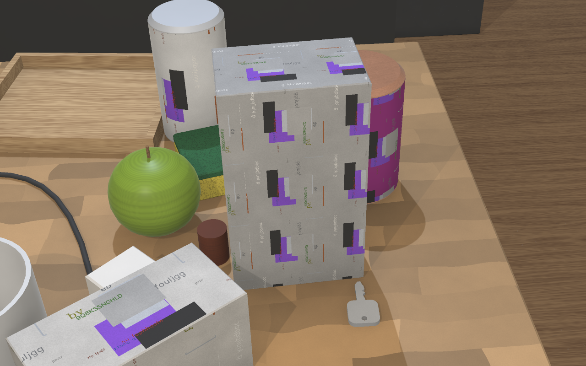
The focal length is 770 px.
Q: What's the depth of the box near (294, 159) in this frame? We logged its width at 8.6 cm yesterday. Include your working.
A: Physical span ≈ 8.6 cm, as given
Endpoints: (223, 169), (368, 155)
Apparent span = √((368 − 223)² + (169 − 155)²) = 146 px
Distance from the camera = focal length × physical span ÷ apparent span = 770 × 8.6 ÷ 146 = 45.4 cm
